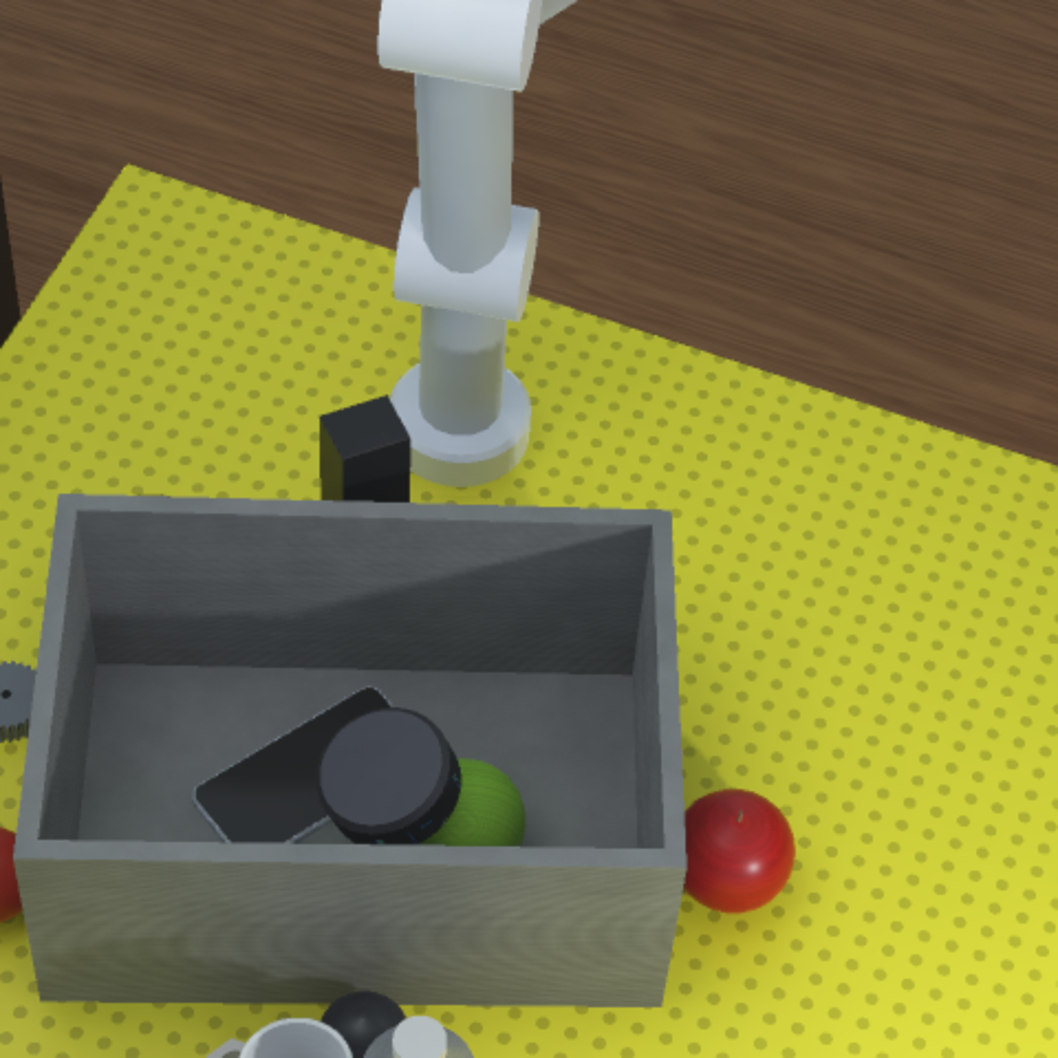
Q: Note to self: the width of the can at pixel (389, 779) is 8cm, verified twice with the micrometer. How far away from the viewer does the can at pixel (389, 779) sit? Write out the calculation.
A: Physical span = 8.0 cm, as given
Opposite edges: (339, 828), (437, 730)
Span in the image = sqrt((437 - 339)^2 + (828 - 730)^2) = 139 px
Focal length: about 2830 px
Depth = focal length * physical span / span in the image = 2830 * 8.0 / 139 = 162.9 cm
